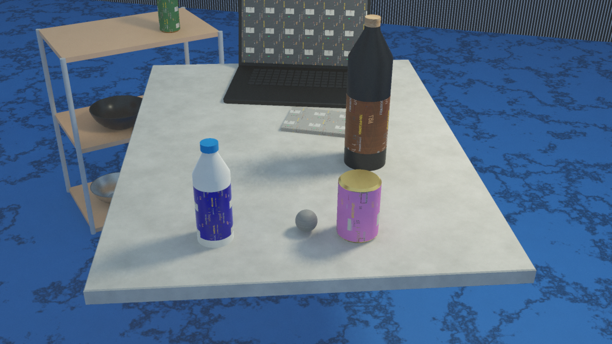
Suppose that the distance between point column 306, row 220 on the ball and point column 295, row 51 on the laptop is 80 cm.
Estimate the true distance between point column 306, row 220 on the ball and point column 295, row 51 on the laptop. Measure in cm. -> 80 cm.
